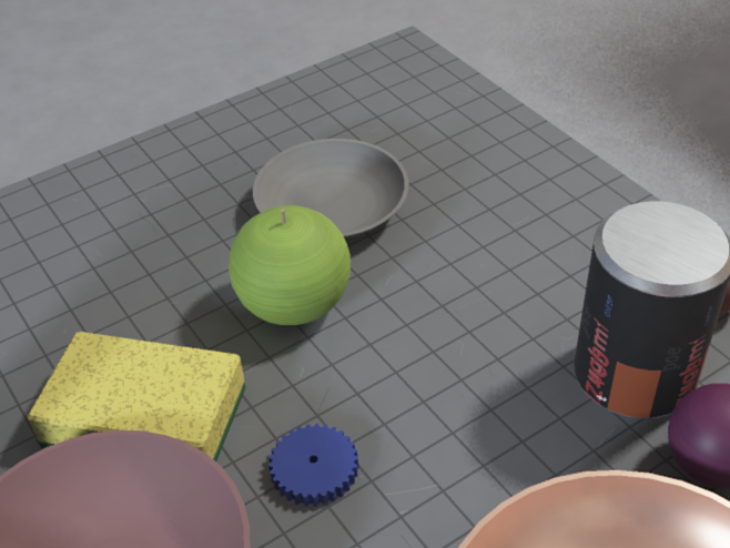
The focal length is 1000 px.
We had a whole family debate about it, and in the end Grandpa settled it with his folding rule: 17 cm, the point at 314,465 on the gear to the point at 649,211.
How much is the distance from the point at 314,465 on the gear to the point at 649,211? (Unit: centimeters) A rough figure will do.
17 cm

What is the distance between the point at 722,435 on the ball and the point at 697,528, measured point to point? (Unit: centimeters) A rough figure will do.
4 cm

